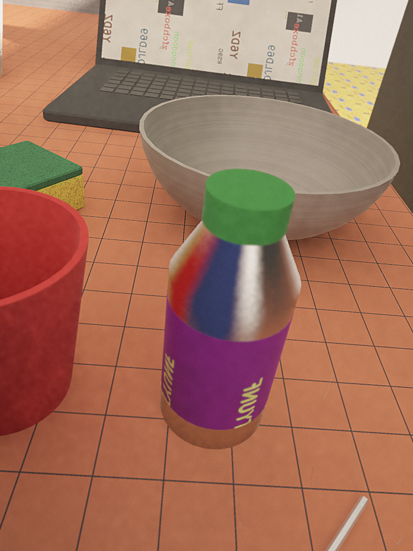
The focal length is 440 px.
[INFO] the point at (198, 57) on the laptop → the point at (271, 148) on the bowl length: 32.2 cm
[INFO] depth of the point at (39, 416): 19.5 cm
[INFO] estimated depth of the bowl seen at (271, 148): 41.9 cm
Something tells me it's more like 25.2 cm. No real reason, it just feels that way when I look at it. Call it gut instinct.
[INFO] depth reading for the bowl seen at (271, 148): 41.9 cm
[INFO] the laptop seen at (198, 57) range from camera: 65.7 cm
